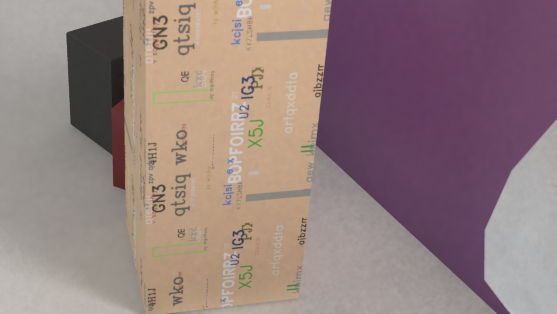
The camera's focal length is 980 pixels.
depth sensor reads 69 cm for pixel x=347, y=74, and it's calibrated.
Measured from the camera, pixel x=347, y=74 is 69 cm away.
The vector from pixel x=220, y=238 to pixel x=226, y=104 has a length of 8.8 cm.
